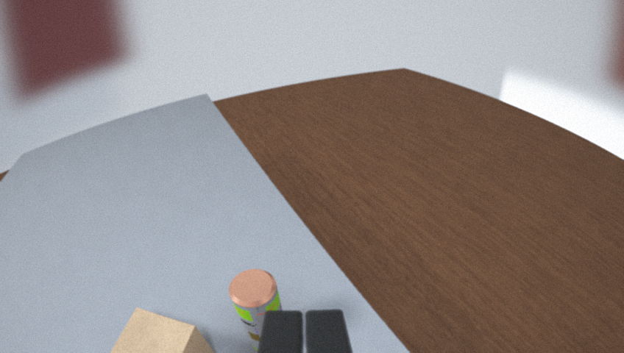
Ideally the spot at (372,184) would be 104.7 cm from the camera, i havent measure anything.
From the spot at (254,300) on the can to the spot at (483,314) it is 141.7 cm.
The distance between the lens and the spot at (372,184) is 223.8 cm.
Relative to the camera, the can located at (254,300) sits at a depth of 28.4 cm.
